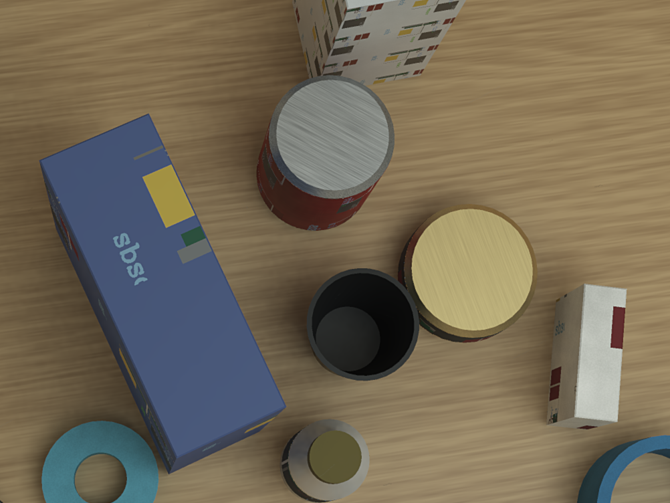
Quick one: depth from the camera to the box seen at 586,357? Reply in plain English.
Its depth is about 101 cm.

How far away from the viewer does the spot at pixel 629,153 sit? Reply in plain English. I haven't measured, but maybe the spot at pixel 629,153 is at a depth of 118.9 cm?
111.1 cm.

